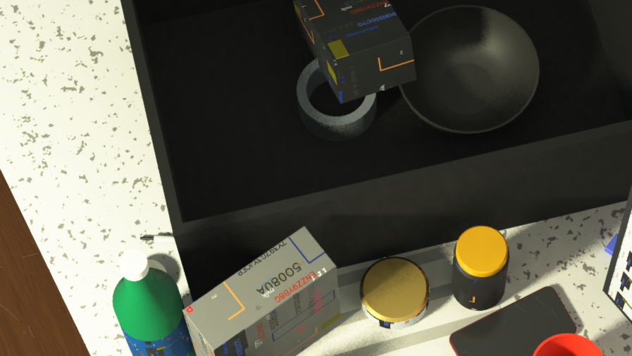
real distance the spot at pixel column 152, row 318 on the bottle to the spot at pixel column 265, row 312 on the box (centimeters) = 13
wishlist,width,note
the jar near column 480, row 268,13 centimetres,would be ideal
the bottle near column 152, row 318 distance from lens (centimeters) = 216
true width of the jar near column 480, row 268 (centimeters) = 6
